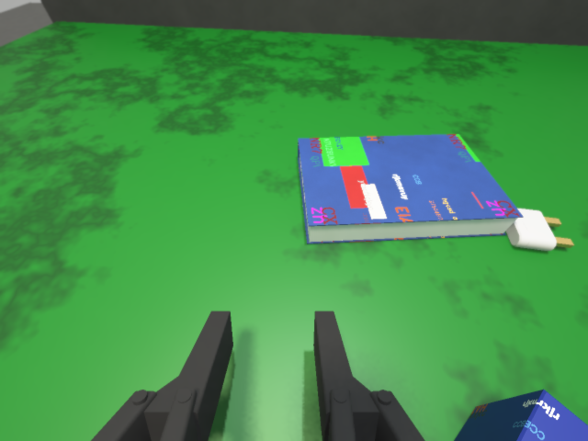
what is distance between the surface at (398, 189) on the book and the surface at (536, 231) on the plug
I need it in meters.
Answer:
0.113
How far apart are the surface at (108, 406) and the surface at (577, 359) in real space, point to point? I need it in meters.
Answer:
0.284
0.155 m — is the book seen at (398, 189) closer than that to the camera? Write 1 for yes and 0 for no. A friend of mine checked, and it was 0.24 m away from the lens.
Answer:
0
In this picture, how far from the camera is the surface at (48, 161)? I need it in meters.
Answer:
0.3
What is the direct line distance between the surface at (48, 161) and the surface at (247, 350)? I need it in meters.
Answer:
0.305
